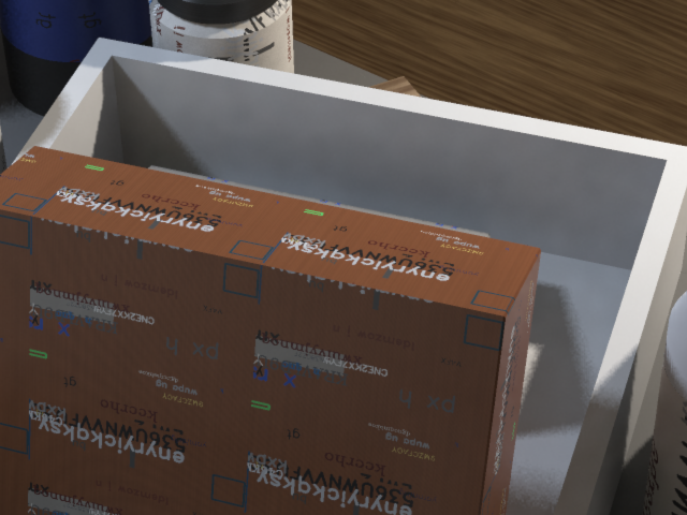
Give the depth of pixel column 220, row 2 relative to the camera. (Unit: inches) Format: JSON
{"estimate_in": 38.4}

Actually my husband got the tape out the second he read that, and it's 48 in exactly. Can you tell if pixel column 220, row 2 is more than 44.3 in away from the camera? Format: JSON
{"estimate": true}

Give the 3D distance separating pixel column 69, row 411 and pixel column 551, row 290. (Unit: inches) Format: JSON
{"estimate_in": 13.7}

